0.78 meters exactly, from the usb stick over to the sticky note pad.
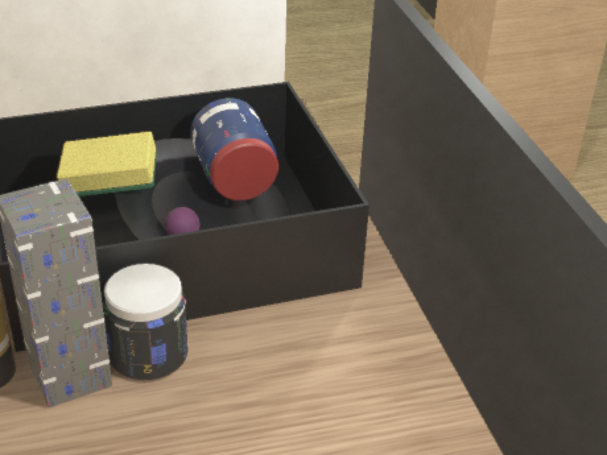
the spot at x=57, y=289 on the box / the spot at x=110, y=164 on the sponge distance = 0.26 meters
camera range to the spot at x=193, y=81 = 1.59 meters
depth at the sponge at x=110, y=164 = 1.1 meters
